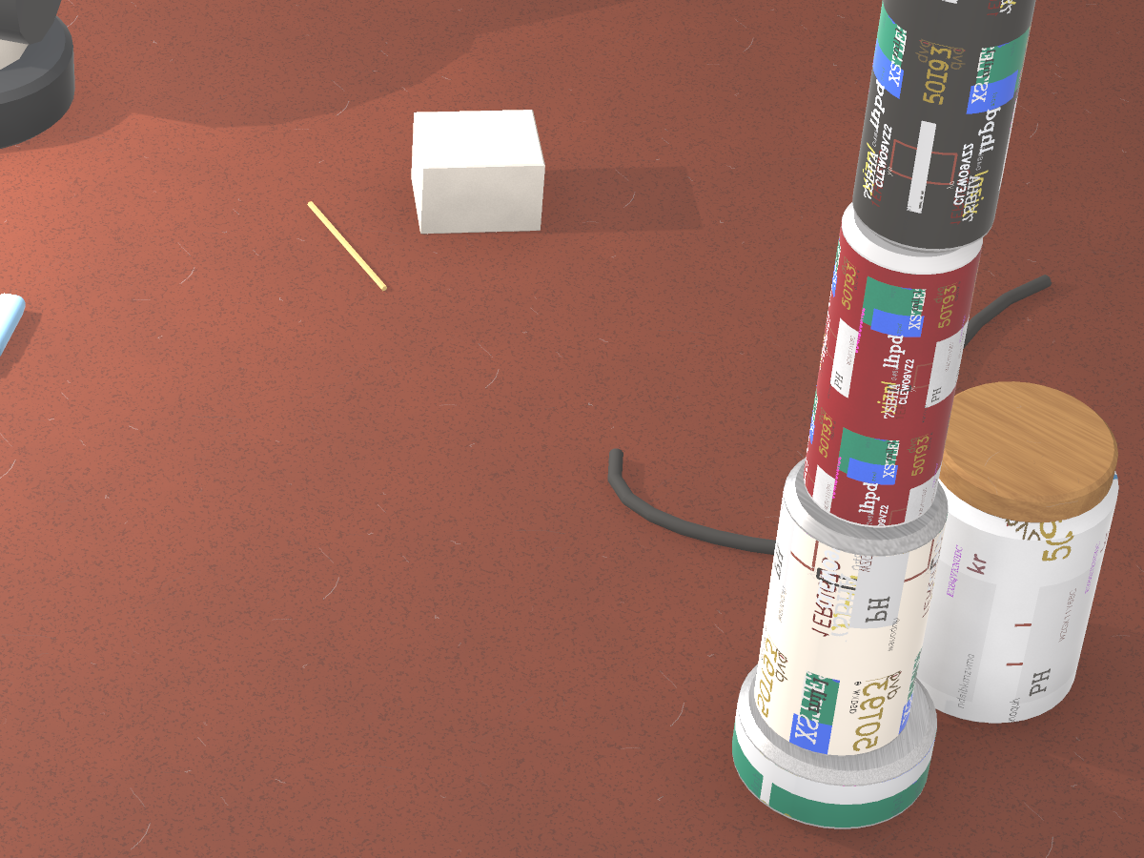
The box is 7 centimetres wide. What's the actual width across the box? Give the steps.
Physical span = 7.0 cm (as stated)
There's nothing to calculate: the width is 7.0 cm.
